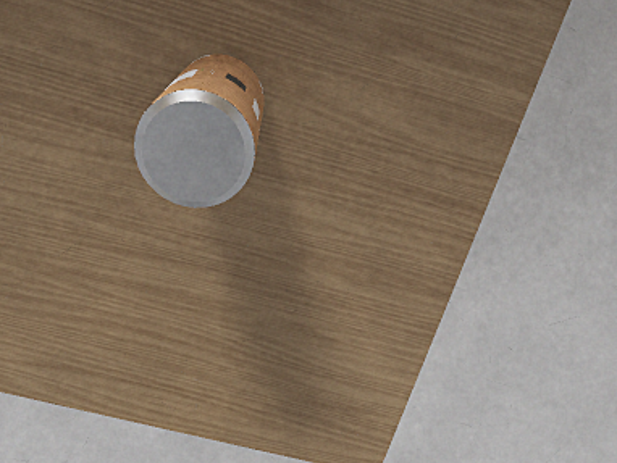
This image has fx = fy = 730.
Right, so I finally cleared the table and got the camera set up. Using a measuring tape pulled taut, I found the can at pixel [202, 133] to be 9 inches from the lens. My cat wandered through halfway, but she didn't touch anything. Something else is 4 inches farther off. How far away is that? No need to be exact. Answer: That would be 13 inches.
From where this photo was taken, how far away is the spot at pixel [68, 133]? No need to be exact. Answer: The depth of the spot at pixel [68, 133] is 13 inches.
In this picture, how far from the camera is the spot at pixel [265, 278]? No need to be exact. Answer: The spot at pixel [265, 278] has a depth from the camera of 14 inches.
